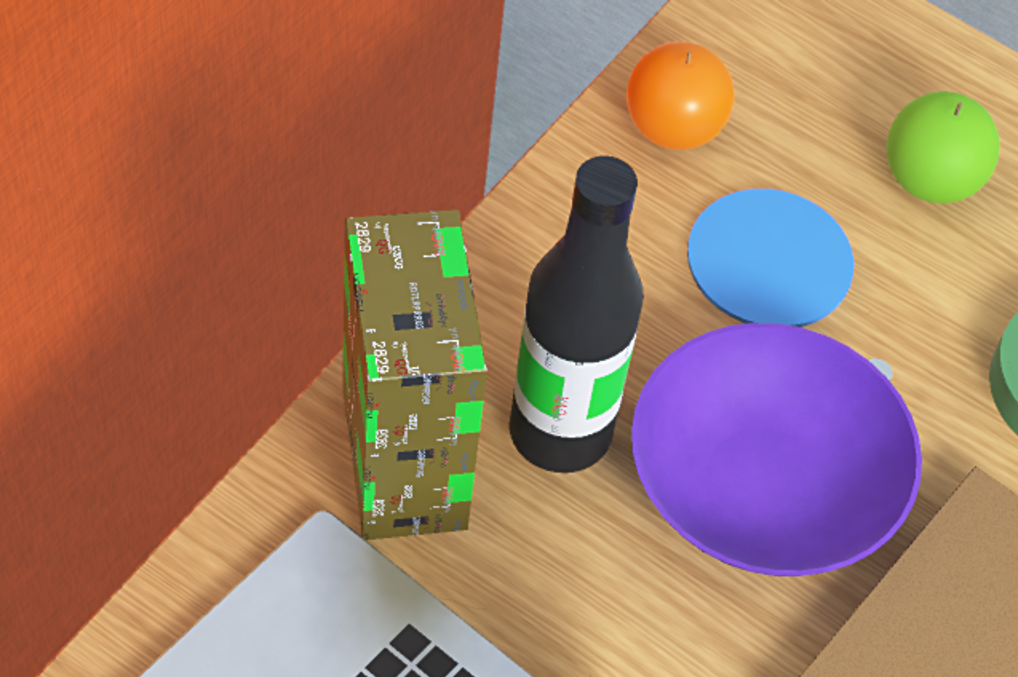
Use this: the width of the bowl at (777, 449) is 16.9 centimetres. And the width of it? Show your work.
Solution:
True size ~ 16.9 cm (from the question)
There's nothing to calculate: the width is 16.9 cm.
